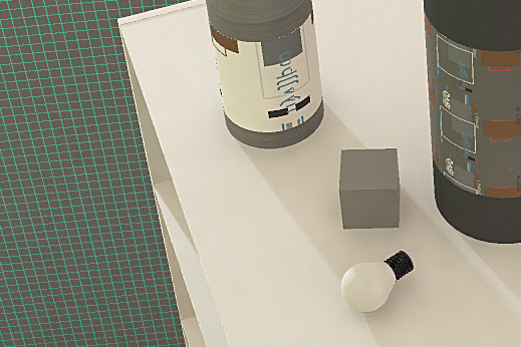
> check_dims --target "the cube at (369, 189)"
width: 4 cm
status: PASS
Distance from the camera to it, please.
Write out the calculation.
True size = 4.0 cm (as stated)
Edges: (339, 188), (399, 188)
Size in pixels = 399 - 339 = 60 px
Focal length ~ 1760 px
Distance from the camera = focal length * true size / size in pixels = 1760 * 4.0 / 60 = 117.3 cm
